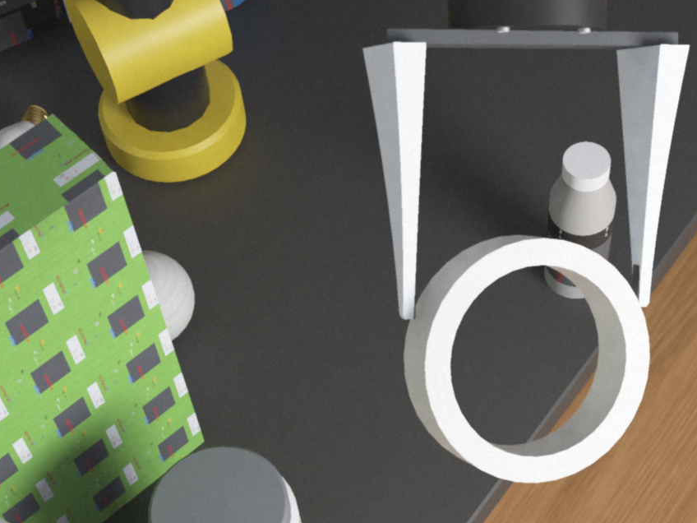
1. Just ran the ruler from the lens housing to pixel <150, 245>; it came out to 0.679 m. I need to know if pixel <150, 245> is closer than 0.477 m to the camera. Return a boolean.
false
